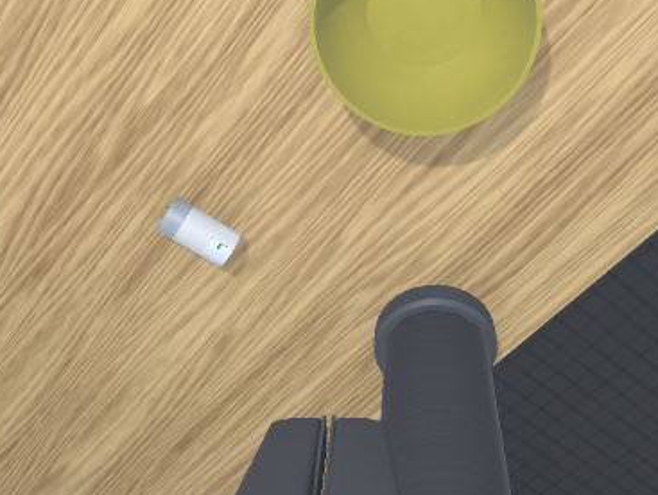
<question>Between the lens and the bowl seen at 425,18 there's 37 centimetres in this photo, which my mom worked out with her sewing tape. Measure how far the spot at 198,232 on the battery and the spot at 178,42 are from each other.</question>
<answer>I get 11.6 centimetres.</answer>
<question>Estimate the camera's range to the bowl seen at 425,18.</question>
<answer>You said it's 37 centimetres.</answer>
